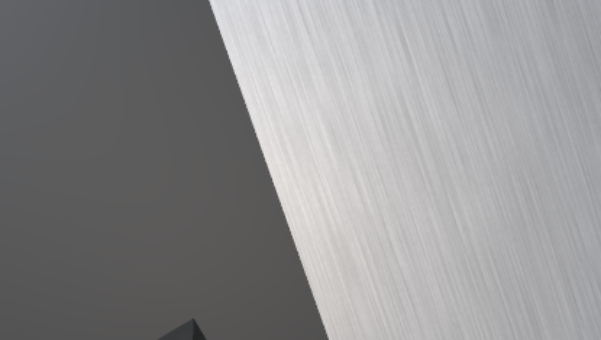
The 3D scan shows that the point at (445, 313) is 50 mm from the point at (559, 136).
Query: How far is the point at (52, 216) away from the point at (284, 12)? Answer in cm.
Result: 7.1 centimetres
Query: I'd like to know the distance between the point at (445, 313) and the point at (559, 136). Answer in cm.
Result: 5 centimetres
